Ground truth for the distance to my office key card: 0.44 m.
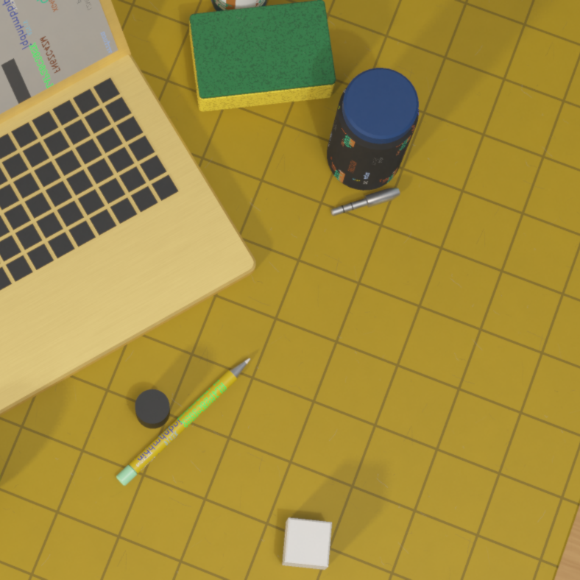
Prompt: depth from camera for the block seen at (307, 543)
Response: 1.29 m

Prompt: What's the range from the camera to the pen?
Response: 1.33 m

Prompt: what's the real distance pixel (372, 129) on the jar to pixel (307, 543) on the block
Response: 0.31 m

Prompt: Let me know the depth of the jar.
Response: 1.26 m

